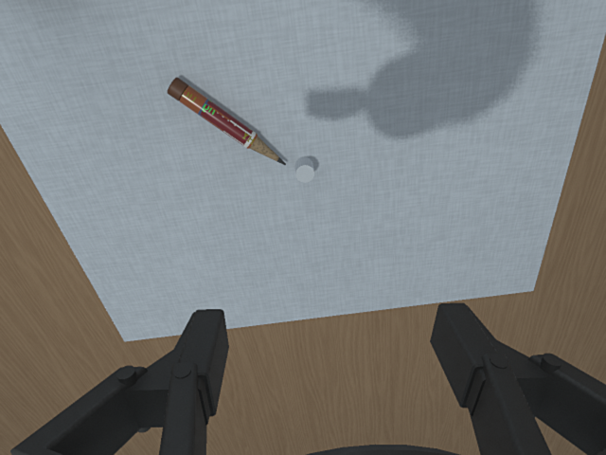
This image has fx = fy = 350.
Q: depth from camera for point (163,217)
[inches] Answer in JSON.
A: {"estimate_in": 15.4}
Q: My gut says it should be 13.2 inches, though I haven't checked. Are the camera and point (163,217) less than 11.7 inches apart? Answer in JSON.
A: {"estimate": false}
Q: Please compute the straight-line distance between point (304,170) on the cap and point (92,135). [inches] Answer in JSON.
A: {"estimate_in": 8.3}
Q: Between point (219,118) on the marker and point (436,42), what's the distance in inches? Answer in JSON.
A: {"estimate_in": 8.1}
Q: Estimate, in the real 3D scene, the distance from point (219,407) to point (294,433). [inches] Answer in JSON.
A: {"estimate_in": 17.2}
